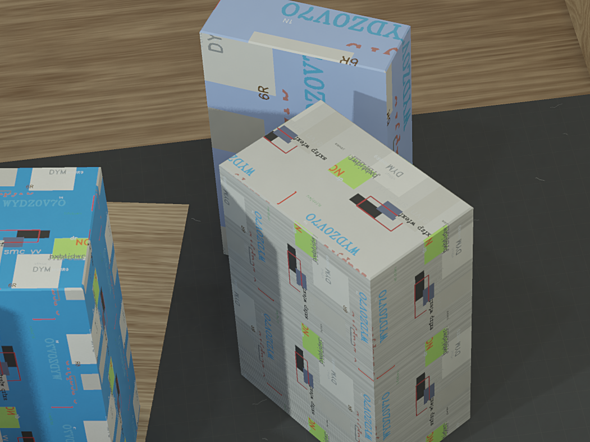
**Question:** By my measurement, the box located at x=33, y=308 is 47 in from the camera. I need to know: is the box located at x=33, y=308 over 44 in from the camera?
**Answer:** yes

